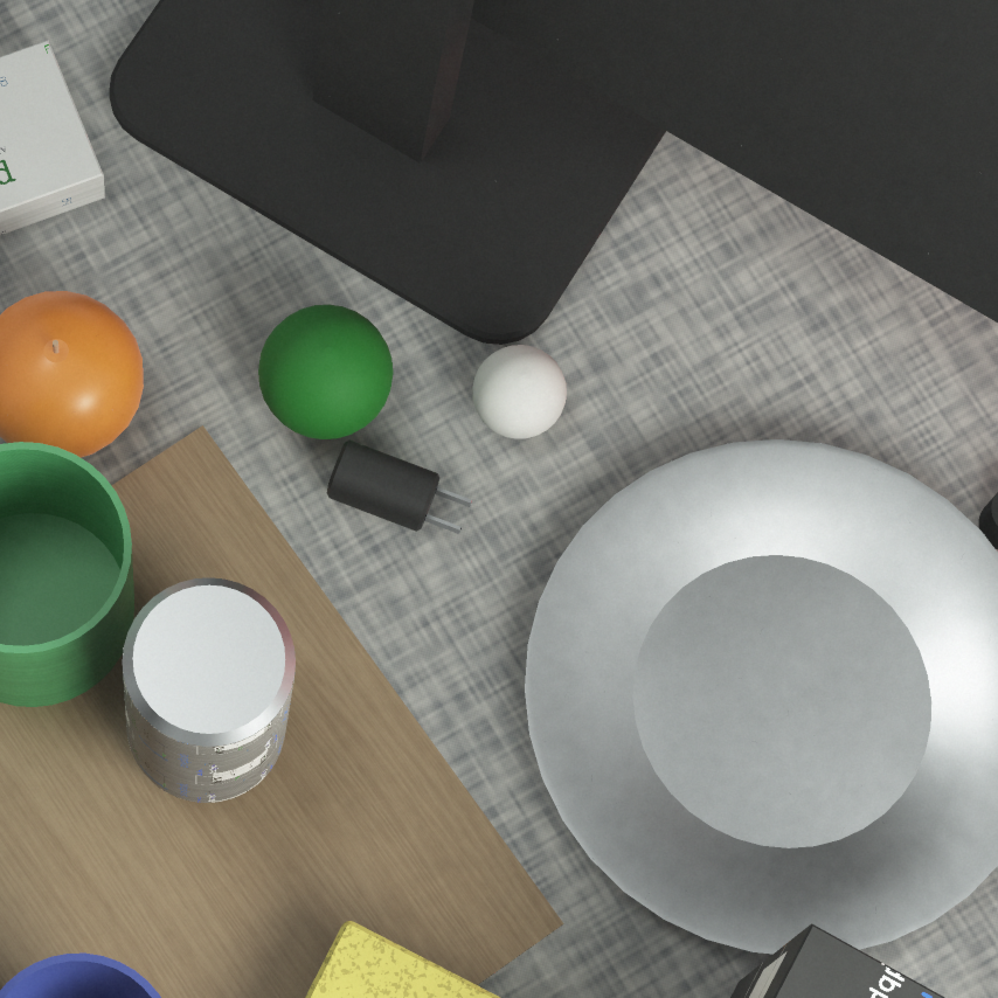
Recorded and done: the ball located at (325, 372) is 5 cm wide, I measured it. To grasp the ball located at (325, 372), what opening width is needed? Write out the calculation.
Real size ≈ 5.0 cm, as given
Answer: 5.0 cm
